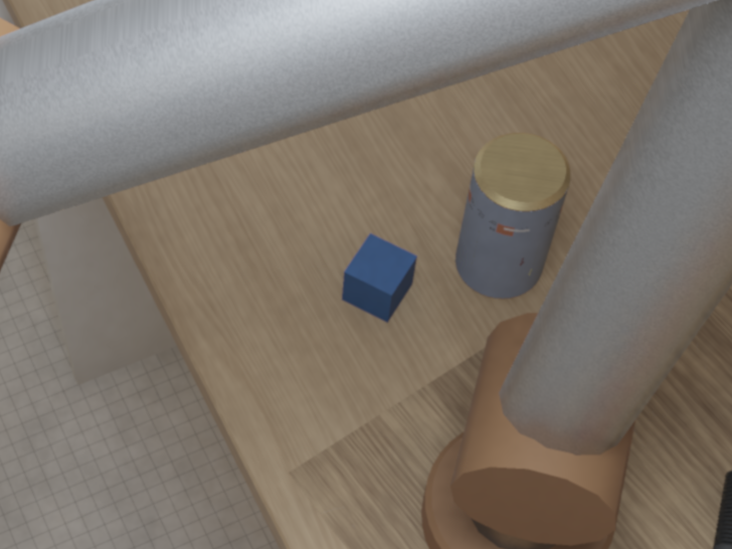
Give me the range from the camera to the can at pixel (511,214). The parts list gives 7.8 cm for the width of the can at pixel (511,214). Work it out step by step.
Actual size = 7.8 cm (your figure)
Endpoints: (466, 205), (556, 225)
Apparent size = √((556 − 466)² + (225 − 205)²) = 92 px
Focal length ≈ 1440 px
Distance = focal length × actual size ÷ apparent size = 1440 × 7.8 ÷ 92 = 122.1 cm
